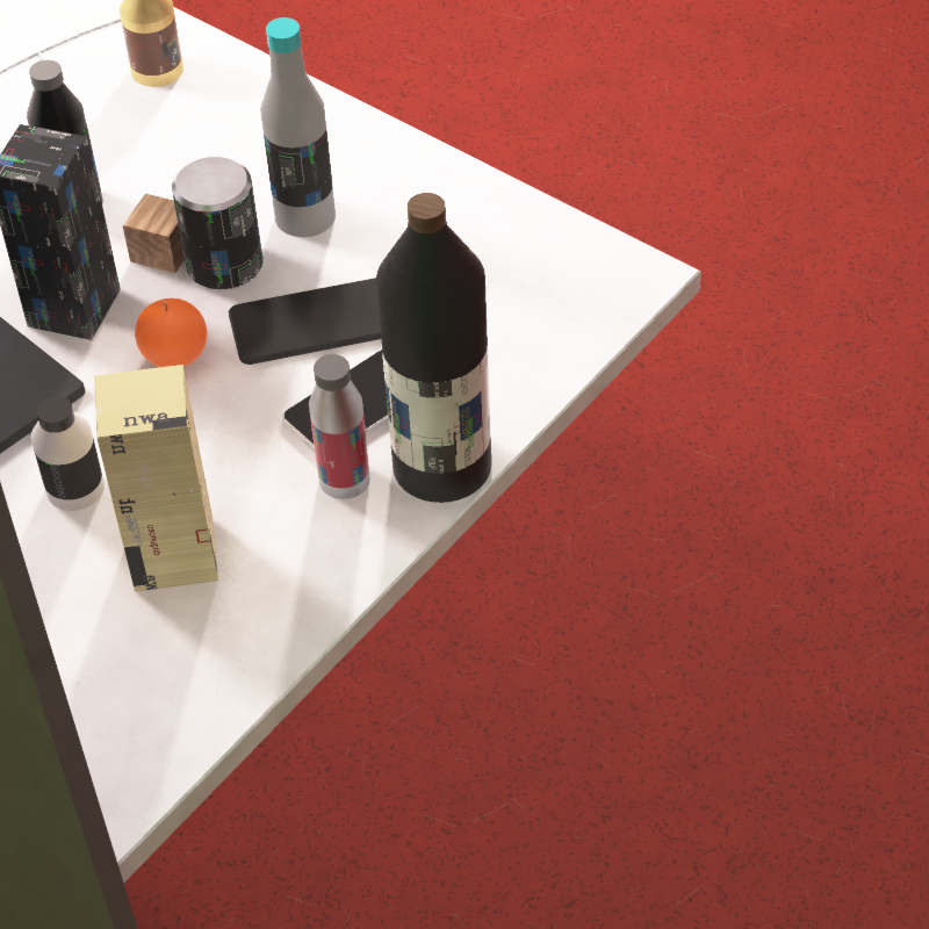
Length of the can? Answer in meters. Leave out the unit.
0.13
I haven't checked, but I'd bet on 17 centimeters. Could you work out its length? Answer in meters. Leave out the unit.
0.13
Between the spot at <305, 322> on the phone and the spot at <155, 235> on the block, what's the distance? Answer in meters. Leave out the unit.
0.17
